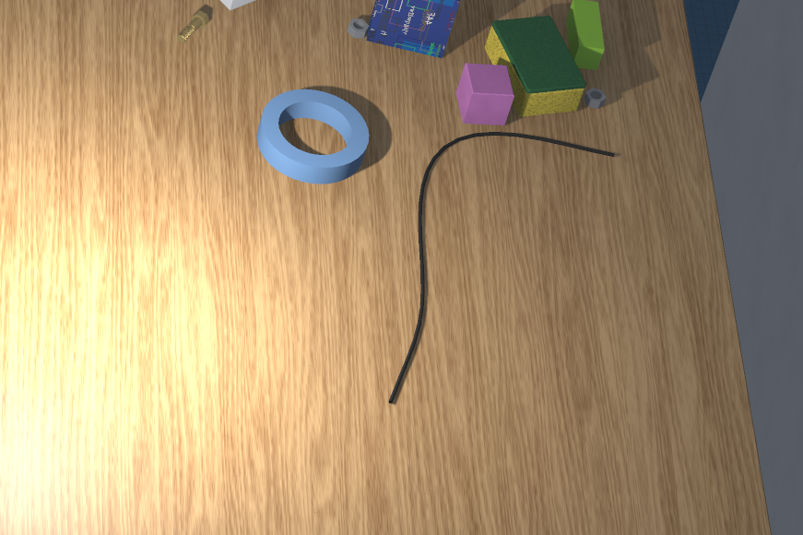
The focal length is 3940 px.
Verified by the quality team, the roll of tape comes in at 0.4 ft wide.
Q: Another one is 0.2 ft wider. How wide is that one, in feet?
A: 0.6 ft
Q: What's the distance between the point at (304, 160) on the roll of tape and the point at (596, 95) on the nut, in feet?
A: around 1.3 ft
